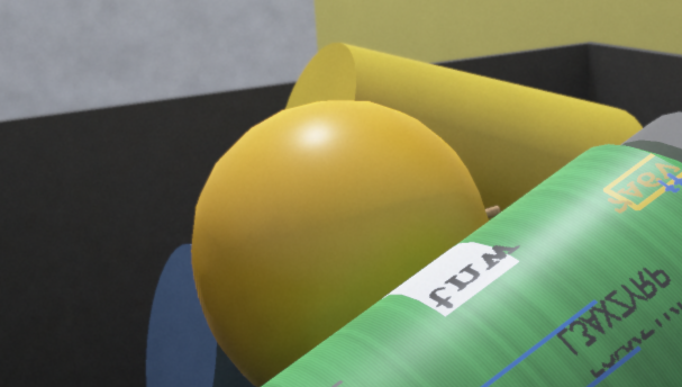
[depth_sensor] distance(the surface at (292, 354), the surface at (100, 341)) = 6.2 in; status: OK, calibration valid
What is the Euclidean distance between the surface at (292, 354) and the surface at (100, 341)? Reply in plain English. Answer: Between the surface at (292, 354) and the surface at (100, 341), the distance is 6.2 in.
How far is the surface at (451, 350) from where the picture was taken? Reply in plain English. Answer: The surface at (451, 350) has a depth from the camera of 9.3 in.
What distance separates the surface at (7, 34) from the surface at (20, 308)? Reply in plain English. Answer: Going straight from the surface at (7, 34) to the surface at (20, 308) covers 84.6 in.
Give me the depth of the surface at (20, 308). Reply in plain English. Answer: Seen from the camera, the surface at (20, 308) lies at a depth of 17.2 in.
